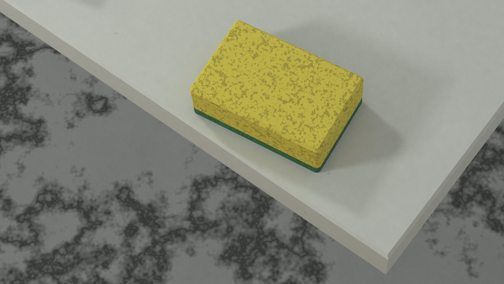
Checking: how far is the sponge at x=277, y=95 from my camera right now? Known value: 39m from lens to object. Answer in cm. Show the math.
39m can't be right, so I'll go by the picture.
Real size ≈ 10.1 cm
Endpoints: (209, 60), (346, 128)
Apparent size = √((346 − 209)² + (128 − 60)²) = 153 px
Focal length ≈ 1130 px
Distance from the camera = focal length × real size / apparent size = 1130 × 10.1 / 153 = 74.6 cm
